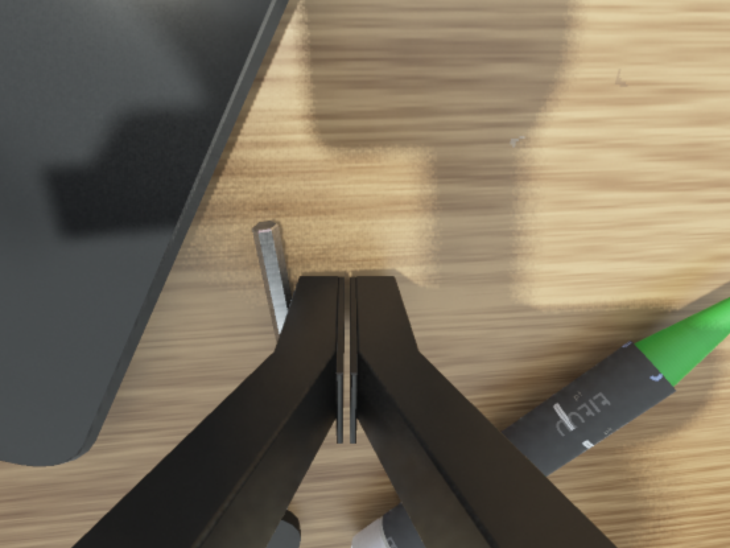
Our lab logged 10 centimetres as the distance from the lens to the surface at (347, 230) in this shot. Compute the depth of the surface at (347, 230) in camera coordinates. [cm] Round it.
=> 10 centimetres
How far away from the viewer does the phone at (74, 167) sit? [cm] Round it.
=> 8 centimetres
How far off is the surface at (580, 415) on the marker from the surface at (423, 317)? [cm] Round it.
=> 4 centimetres
